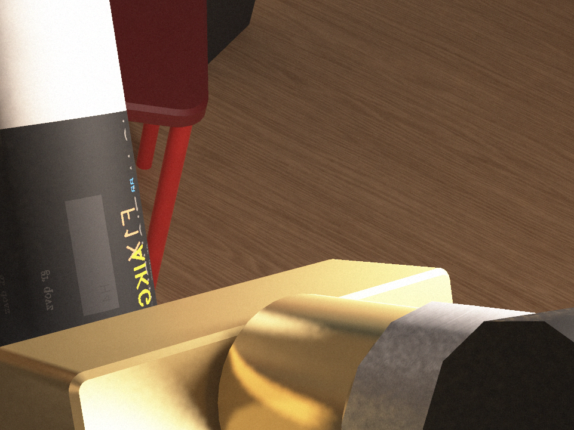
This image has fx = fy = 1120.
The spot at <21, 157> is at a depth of 35.4 cm.
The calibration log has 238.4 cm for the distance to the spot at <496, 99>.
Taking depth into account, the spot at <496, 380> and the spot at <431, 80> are 223.8 cm apart.
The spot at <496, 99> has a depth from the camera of 238.4 cm.
